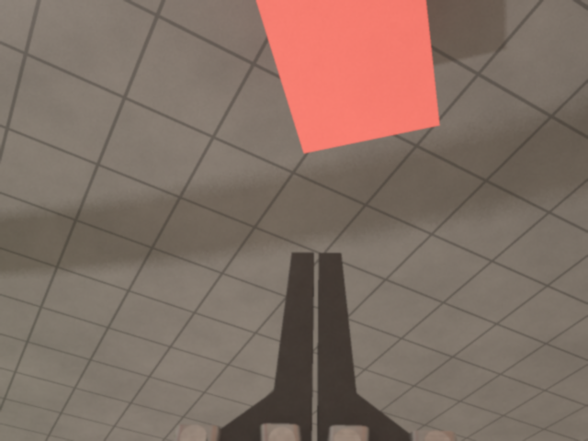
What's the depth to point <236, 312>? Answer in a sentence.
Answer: Point <236, 312> is at a depth of 41.9cm.
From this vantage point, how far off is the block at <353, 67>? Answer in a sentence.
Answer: The block at <353, 67> sits 21.5cm from the camera.
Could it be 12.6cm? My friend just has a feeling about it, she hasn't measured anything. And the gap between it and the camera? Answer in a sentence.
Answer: The camera sees the block at <353, 67> at a depth of 21.5cm.
